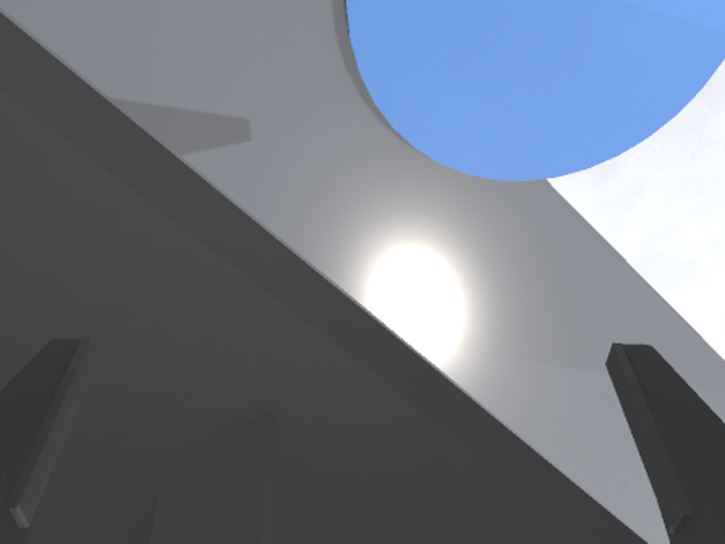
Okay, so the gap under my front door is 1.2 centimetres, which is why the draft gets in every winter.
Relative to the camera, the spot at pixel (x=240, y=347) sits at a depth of 148.9 centimetres.
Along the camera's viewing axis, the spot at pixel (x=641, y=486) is 29.8 centimetres out.
